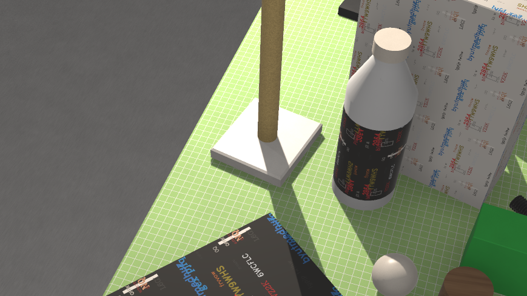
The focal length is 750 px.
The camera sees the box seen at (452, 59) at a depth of 630 mm.
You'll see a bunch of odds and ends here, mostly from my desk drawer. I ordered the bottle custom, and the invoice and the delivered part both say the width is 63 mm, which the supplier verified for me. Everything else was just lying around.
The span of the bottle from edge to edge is 63 mm.
